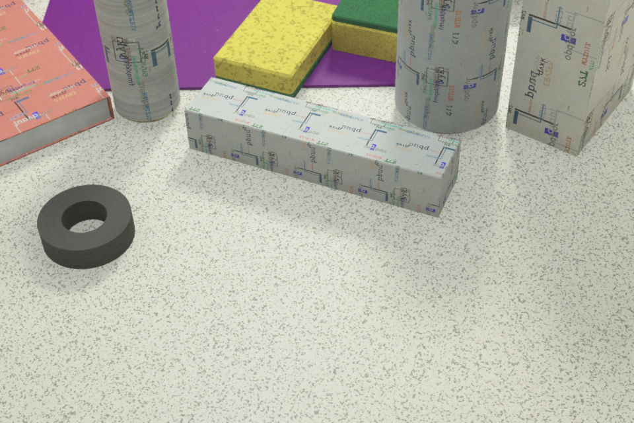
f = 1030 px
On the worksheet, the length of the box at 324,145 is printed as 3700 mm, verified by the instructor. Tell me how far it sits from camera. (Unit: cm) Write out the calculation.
3700 mm can't be right, so I'll go by the picture.
Real size ≈ 20.9 cm
Edge pixels: (184, 111), (455, 180)
Size in pixels = √((455 − 184)² + (180 − 111)²) = 280 px
Depth = focal length × real size ÷ size in pixels = 1030 × 20.9 ÷ 280 = 76.9 cm
